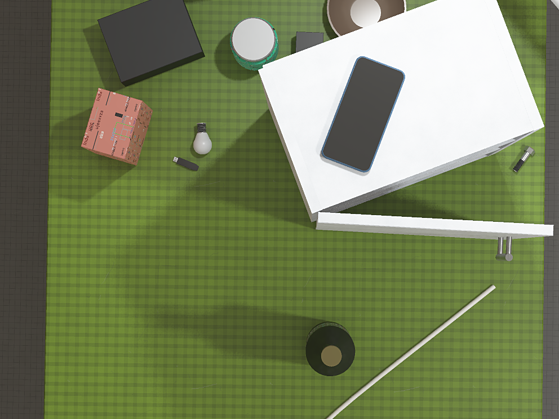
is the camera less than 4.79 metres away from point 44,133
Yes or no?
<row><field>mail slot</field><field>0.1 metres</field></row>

yes

